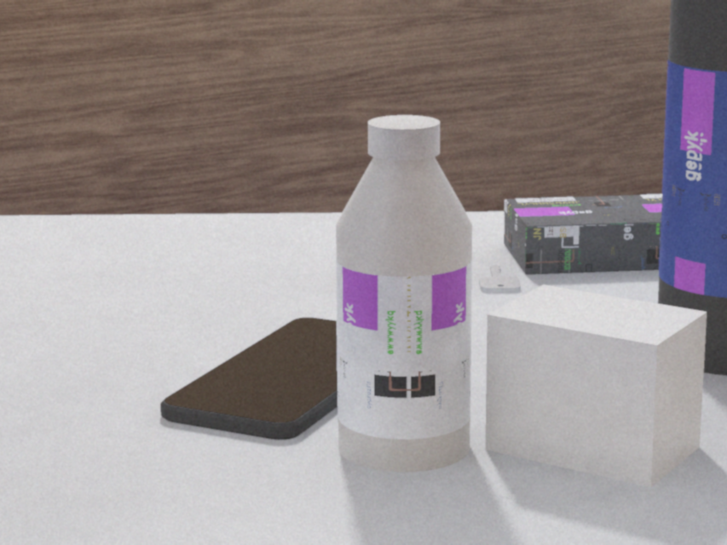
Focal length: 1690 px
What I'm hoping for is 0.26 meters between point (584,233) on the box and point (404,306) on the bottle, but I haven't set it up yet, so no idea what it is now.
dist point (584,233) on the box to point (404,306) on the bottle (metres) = 0.33
